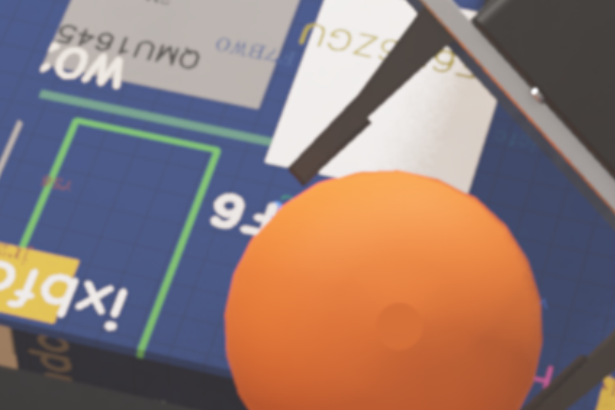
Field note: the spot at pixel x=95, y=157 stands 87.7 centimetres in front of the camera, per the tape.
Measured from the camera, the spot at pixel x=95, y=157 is 87.7 centimetres away.
